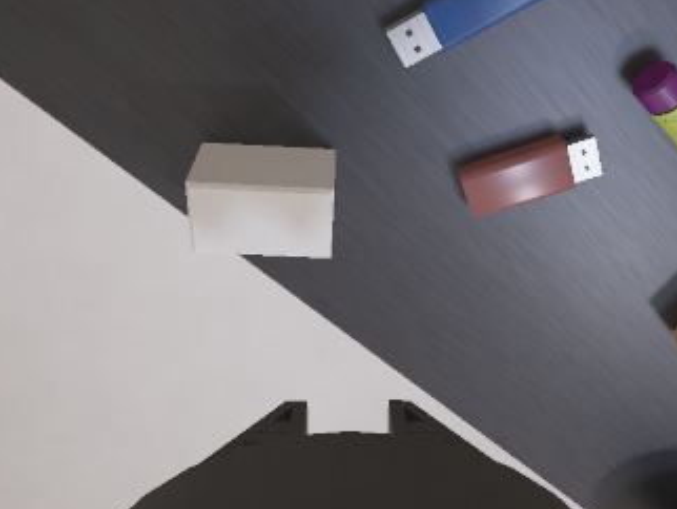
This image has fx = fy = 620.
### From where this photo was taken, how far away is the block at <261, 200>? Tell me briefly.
It's roughly 17.5 centimeters from the lens.

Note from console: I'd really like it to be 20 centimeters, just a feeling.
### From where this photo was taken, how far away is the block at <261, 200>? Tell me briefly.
Looks like 17.5 centimeters.

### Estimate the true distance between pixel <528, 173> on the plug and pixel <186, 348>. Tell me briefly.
130 centimeters or so.

